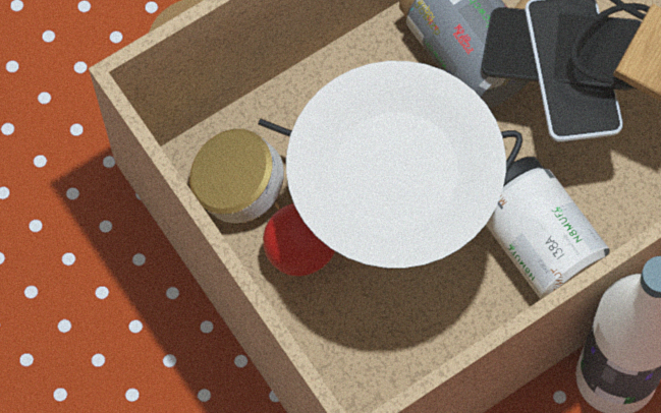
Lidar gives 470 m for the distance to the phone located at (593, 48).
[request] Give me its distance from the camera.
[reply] I think there's been a mix-up: it looks like 1.94 m, not 470 m.
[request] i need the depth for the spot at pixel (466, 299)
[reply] 1.98 m
